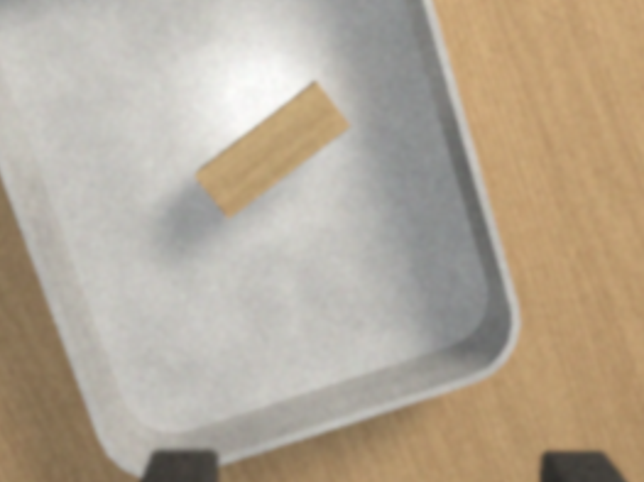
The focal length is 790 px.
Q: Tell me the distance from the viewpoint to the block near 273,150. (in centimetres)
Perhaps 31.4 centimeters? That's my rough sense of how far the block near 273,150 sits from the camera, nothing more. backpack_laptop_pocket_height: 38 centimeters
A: Roughly 36.3 centimetres
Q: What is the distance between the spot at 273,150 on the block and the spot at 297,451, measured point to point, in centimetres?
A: Roughly 16.5 centimetres
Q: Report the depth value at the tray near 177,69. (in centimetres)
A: Roughly 37.8 centimetres
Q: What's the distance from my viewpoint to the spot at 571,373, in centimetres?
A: Roughly 42.8 centimetres
